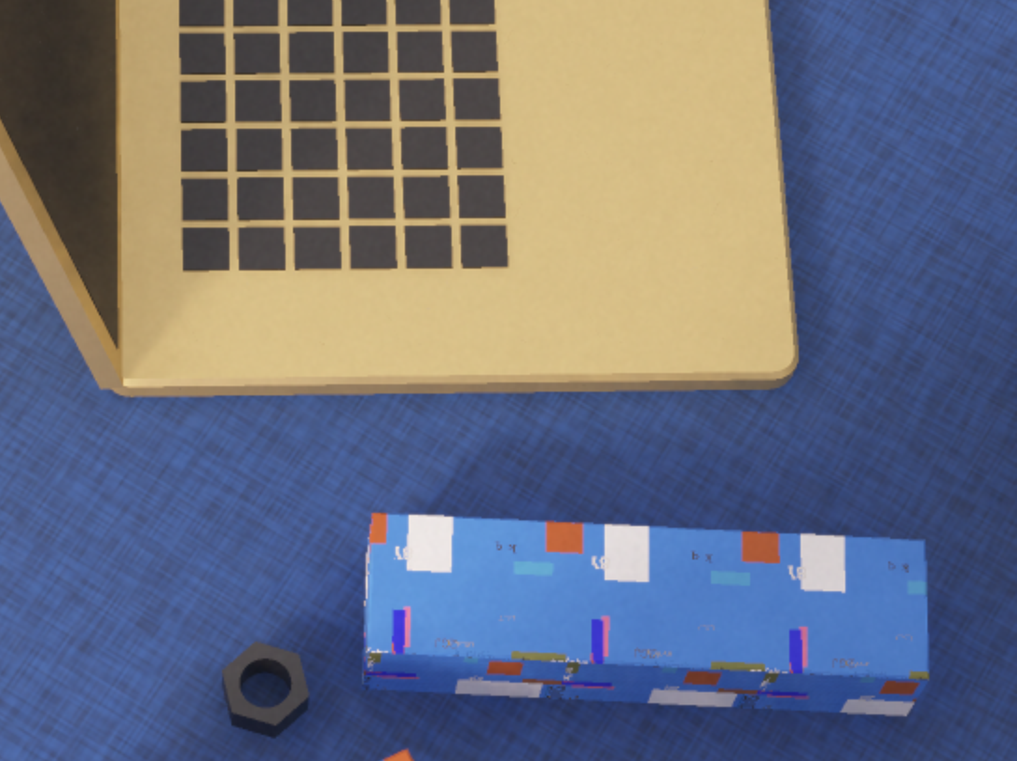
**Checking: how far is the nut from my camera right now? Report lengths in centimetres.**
105.1

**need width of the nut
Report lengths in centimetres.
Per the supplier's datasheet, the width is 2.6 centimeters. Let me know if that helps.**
2.6

